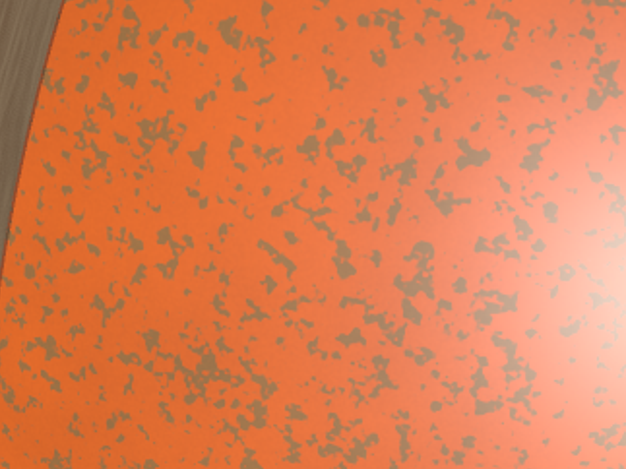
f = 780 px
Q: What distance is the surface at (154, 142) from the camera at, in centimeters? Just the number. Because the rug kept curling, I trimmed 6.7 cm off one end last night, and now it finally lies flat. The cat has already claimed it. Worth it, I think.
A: 13.1
